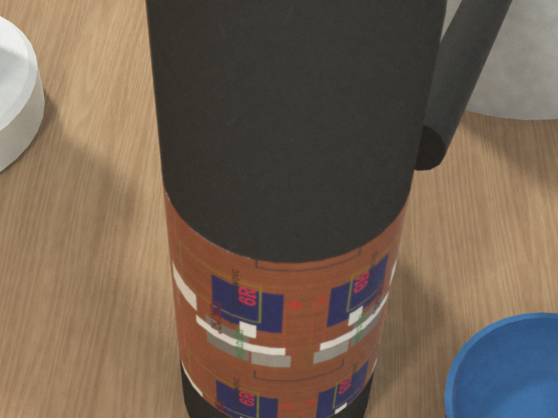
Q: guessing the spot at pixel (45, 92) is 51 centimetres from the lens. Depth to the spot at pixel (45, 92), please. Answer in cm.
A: It's roughly 58.9 centimetres from the lens.
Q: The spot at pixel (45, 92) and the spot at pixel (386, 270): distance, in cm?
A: Roughly 30.6 centimetres in a straight line.
